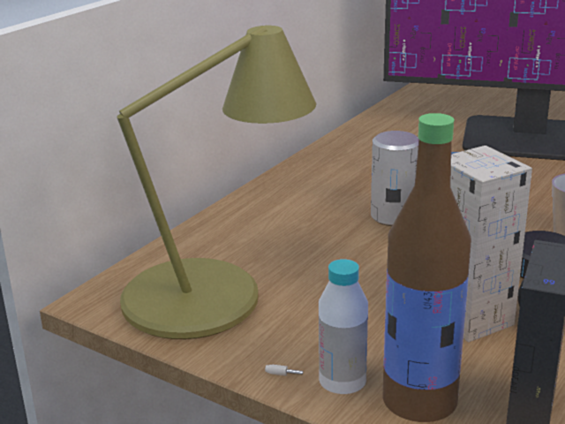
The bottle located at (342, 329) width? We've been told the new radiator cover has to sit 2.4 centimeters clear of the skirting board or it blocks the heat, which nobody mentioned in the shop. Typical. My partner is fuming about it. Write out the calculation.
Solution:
Distance ≈ 86.3 cm
Edges: (319, 326), (367, 326)
Size in pixels = 367 - 319 = 48 px
Focal length ≈ 860 px
Physical size = distance · size in pixels / focal length = 86.3 · 48 / 860 = 4.8 cm
